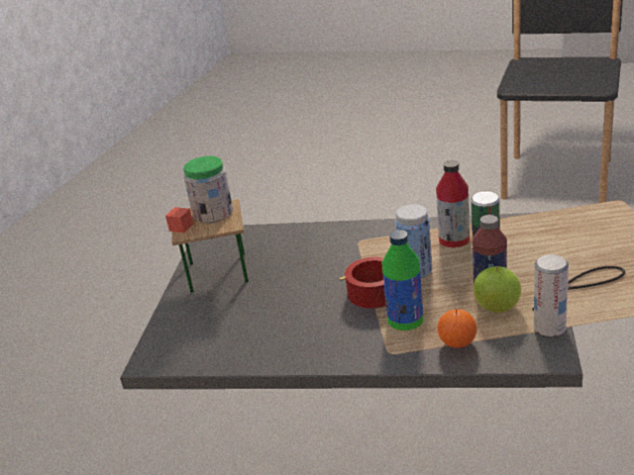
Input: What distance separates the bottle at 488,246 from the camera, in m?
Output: Approximately 1.41 m.
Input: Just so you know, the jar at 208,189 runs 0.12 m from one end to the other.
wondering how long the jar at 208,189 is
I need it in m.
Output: 0.12 m.
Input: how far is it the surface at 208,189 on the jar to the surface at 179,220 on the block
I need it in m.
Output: I get 0.08 m.
